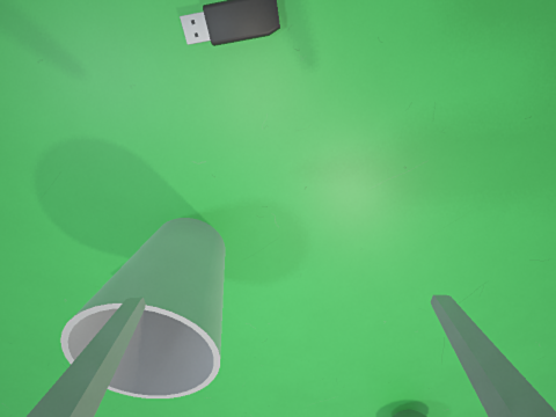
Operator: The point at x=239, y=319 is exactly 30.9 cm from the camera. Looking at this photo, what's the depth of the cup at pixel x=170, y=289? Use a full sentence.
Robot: Measured from the camera, the cup at pixel x=170, y=289 is 16.5 cm away.
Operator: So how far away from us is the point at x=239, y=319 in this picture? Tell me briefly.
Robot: The point at x=239, y=319 is at a depth of 30.9 cm.
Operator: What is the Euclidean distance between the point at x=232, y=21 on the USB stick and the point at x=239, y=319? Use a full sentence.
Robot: The direct distance between the point at x=232, y=21 on the USB stick and the point at x=239, y=319 works out to 26.8 cm.
